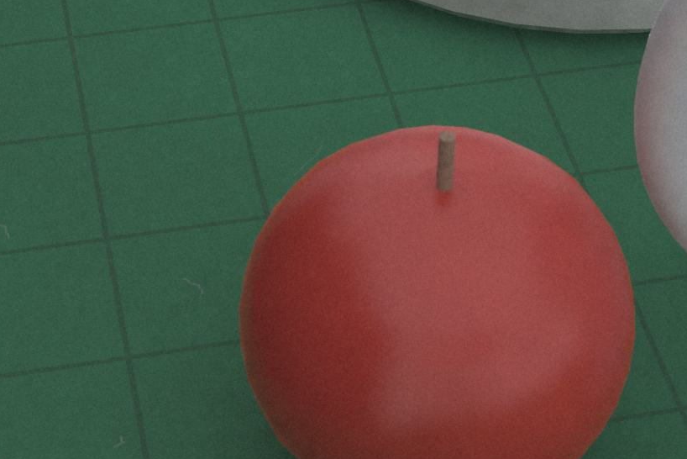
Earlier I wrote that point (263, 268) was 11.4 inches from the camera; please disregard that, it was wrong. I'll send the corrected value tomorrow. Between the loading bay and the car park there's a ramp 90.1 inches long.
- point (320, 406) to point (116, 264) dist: 3.3 inches
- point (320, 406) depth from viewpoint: 12.2 inches
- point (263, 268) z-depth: 12.6 inches
